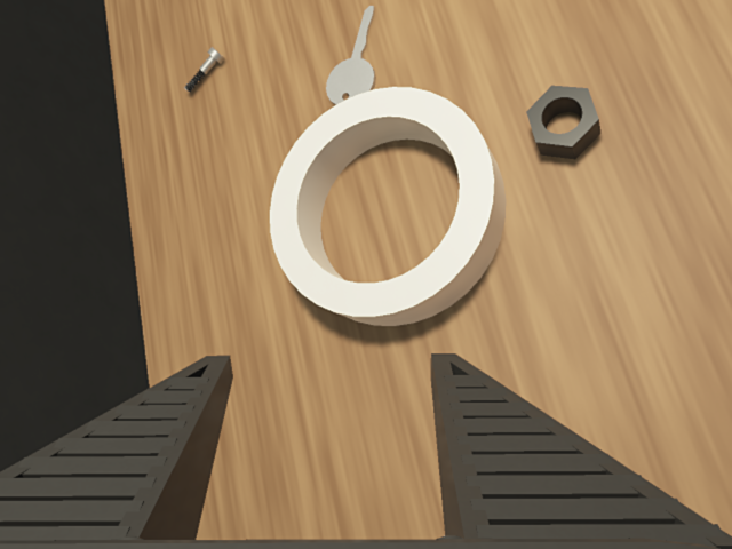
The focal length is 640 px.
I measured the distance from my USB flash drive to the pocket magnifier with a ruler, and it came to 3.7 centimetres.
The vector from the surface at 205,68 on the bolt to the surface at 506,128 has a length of 17.7 centimetres.
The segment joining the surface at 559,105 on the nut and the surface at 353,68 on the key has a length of 10.7 centimetres.
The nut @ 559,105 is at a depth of 27 centimetres.
